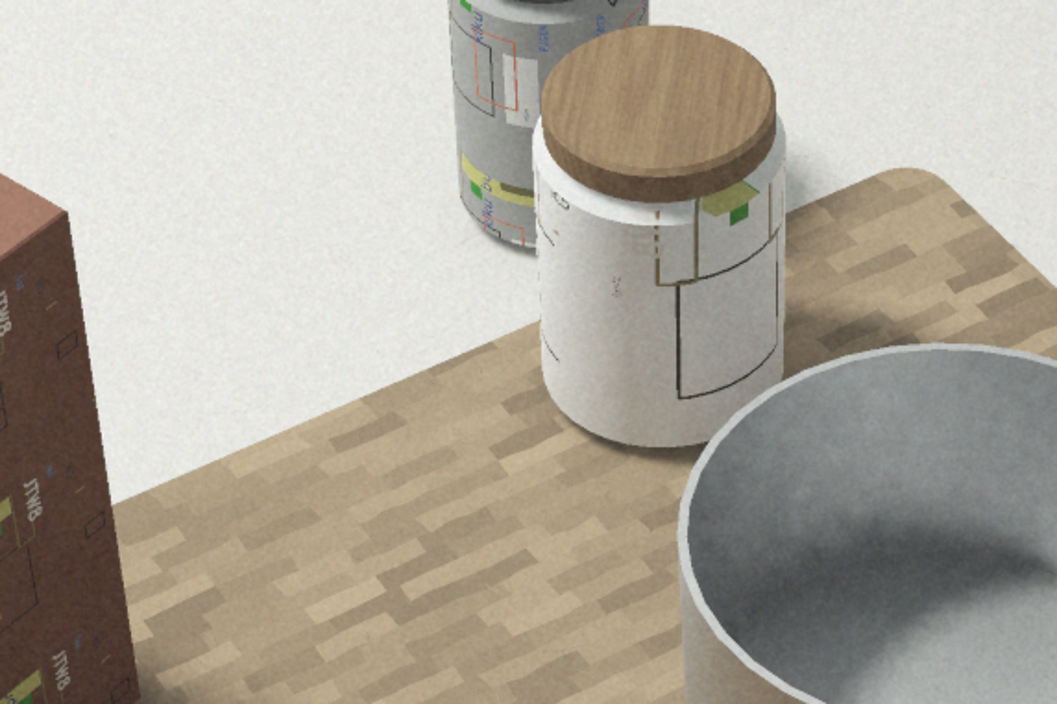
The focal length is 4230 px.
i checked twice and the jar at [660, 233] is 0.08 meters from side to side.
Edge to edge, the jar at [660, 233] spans 0.08 meters.
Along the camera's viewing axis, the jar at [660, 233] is 1.33 meters out.
